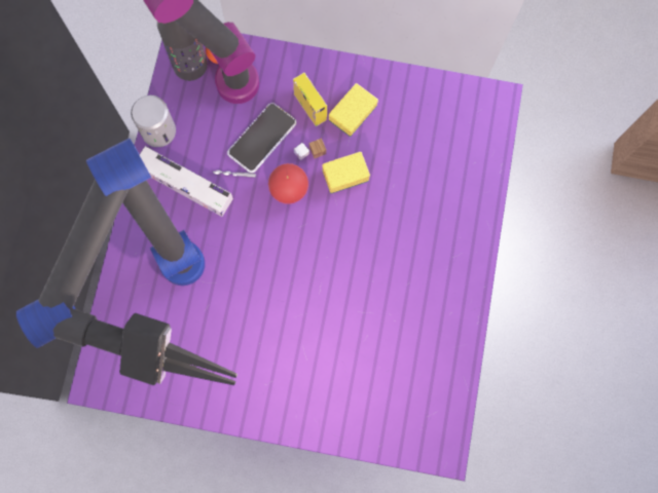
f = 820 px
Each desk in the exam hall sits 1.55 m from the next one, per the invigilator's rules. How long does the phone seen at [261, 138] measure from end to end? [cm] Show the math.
Depth: about 176.0 cm
Opposite edges: (239, 163), (284, 111)
Span in pixels = sqrt((284 - 239)^2 + (163 - 111)^2) = 69 px
Physical span = depth * span in pixels / focal length = 176.0 * 69 / 820 = 14.8 cm
